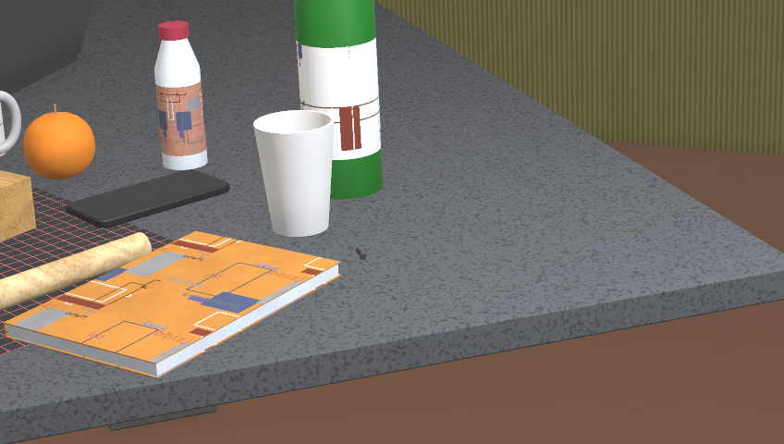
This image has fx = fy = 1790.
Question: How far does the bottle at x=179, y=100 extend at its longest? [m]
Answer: 0.15 m.

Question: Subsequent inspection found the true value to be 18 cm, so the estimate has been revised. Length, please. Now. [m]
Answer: 0.18 m.

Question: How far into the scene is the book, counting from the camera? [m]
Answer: 1.73 m.

